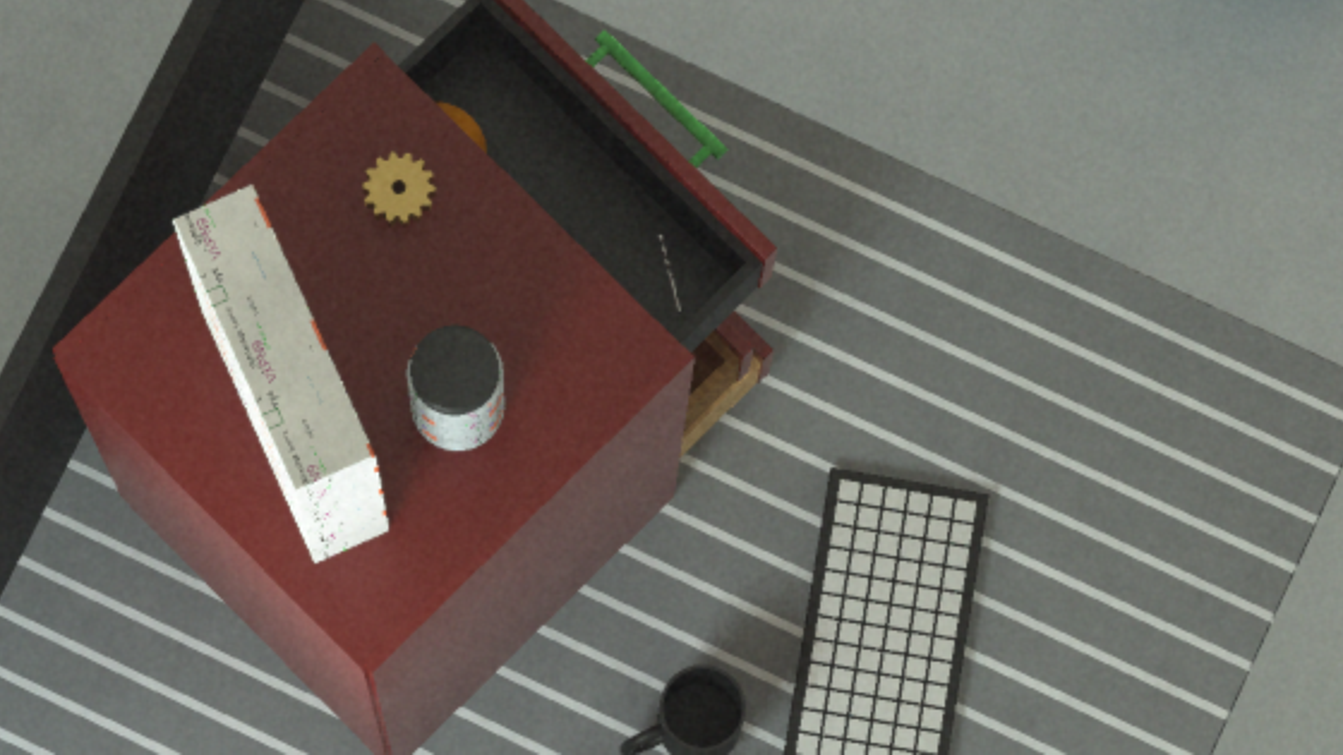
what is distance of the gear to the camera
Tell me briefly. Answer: Somewhere near 12 feet.
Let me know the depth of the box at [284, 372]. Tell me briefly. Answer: About 11 feet from the camera.
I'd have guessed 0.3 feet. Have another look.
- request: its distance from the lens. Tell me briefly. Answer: About 11 feet from the camera.
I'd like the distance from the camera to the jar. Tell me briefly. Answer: 11.5 feet from the camera.
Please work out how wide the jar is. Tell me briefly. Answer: 0.2 feet, roughly.
